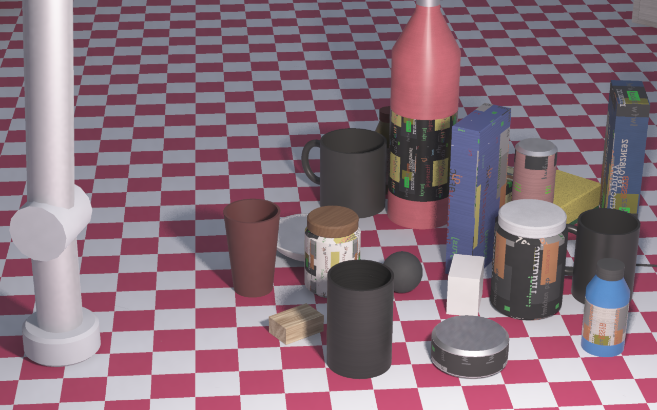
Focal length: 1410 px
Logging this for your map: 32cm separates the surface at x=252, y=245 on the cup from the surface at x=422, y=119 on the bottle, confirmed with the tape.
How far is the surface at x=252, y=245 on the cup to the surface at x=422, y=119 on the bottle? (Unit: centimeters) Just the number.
32
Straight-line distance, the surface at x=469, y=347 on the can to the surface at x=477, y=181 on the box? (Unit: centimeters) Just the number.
26
